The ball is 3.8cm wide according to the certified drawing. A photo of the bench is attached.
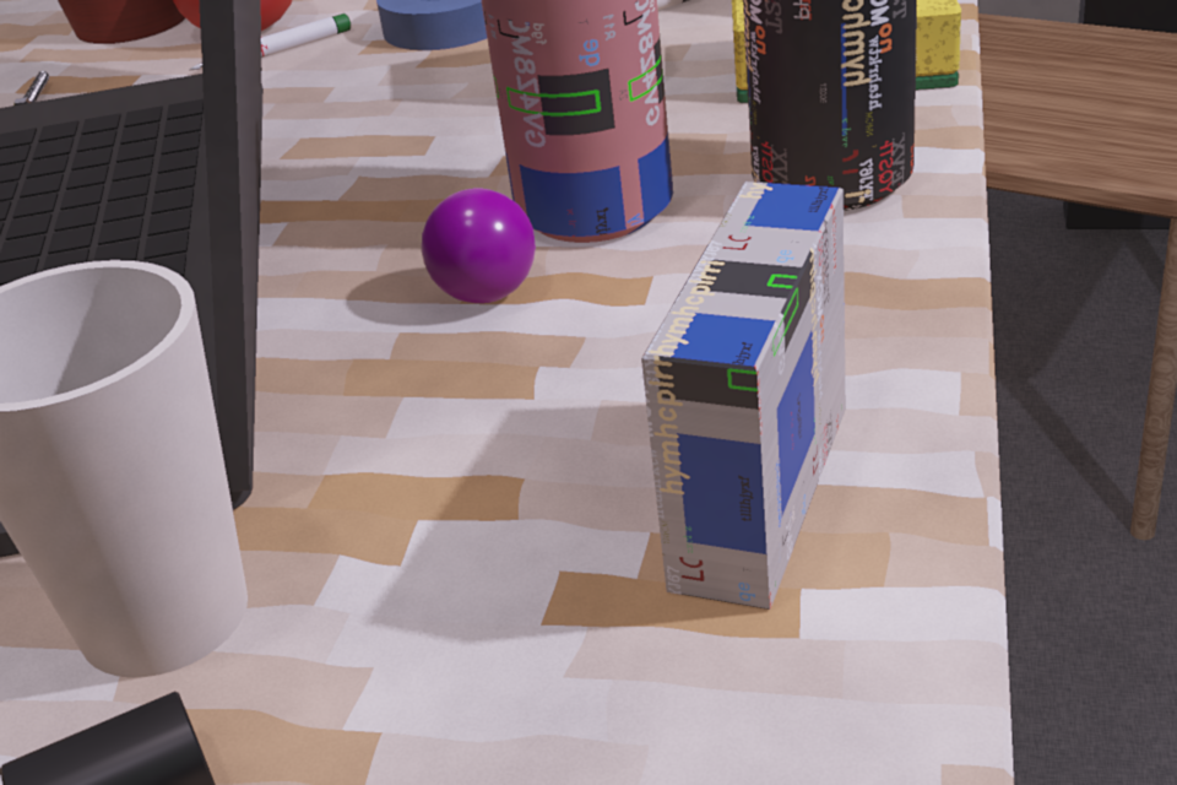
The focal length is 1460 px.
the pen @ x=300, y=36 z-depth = 73.5cm
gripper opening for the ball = 3.8cm
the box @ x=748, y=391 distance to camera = 33.1cm
